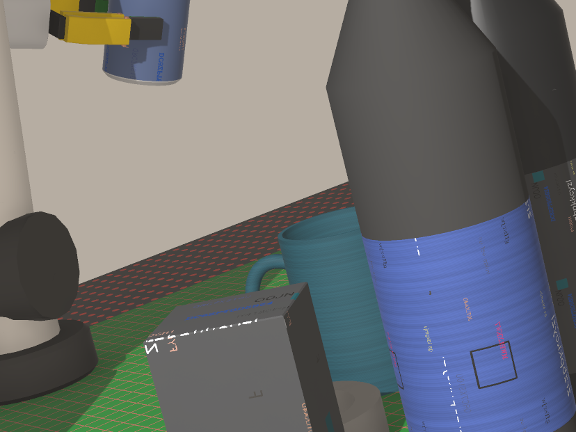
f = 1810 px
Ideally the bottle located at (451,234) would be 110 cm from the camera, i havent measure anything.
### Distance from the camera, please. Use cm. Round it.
88 cm.

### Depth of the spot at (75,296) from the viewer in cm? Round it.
143 cm.

